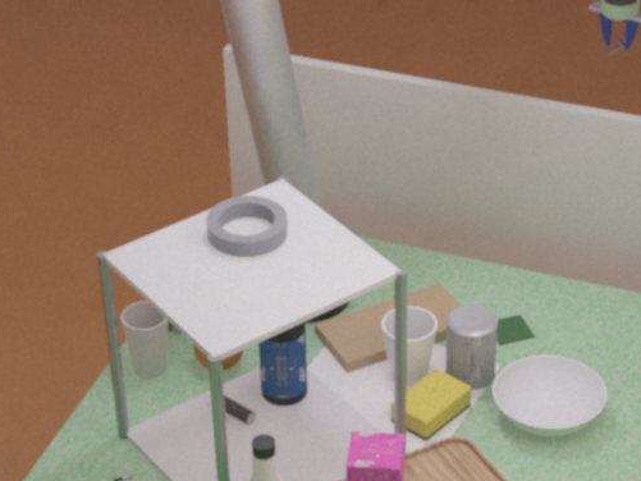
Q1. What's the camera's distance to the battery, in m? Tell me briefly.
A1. I'd say 2.73 metres.

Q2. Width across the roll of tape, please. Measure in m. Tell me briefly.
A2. Probably around 0.11 metres.

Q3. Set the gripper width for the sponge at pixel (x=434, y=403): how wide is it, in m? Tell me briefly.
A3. 0.08 metres

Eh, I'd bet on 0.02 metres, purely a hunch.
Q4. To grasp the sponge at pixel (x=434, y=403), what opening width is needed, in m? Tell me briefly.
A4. roughly 0.08 metres

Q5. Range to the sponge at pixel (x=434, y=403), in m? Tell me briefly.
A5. 2.72 metres.

